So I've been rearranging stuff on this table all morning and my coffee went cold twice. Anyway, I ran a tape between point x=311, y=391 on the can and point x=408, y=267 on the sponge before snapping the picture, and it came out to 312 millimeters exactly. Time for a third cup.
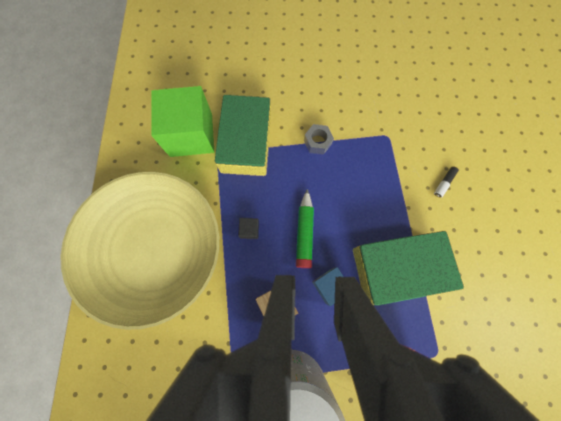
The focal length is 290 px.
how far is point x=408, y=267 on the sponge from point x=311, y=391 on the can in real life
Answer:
312 millimeters
